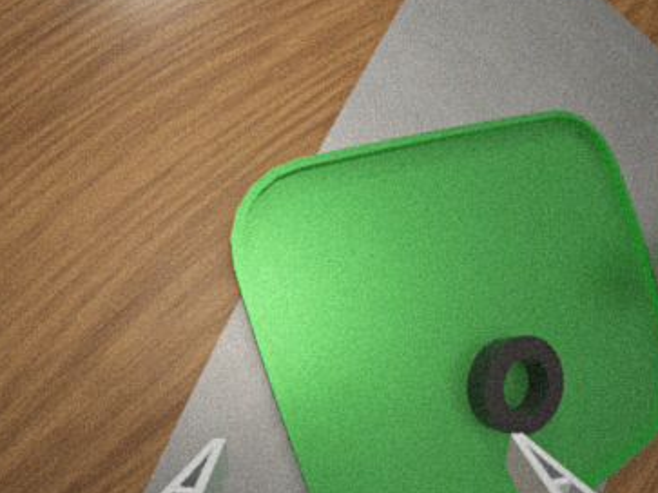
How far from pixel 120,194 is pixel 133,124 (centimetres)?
~4 centimetres.
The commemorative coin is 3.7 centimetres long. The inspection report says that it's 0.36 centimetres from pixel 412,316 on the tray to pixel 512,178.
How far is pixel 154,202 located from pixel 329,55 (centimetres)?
~14 centimetres.
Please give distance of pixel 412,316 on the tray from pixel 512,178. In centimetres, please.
That 0.36 centimetres doesn't fit this picture. I'd estimate 11 centimetres.
